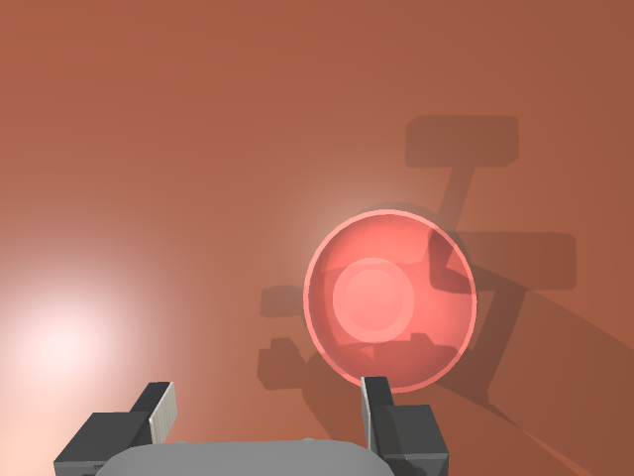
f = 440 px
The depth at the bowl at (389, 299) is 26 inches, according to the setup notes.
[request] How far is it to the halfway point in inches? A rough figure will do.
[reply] Going by the figure you gave, it's 13 inches.
